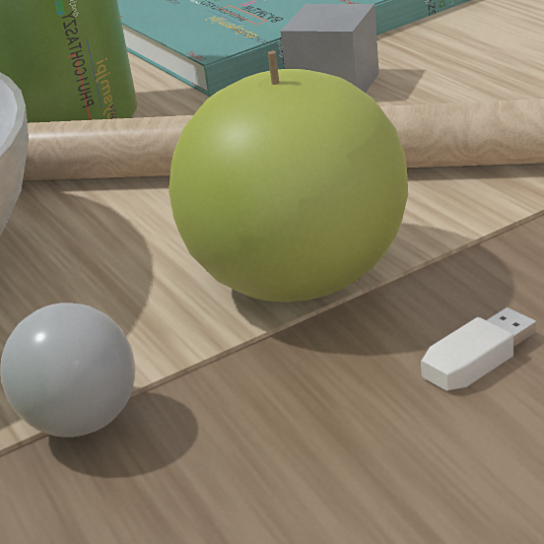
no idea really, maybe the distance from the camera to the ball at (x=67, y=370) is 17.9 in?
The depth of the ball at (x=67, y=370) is 12.8 in.
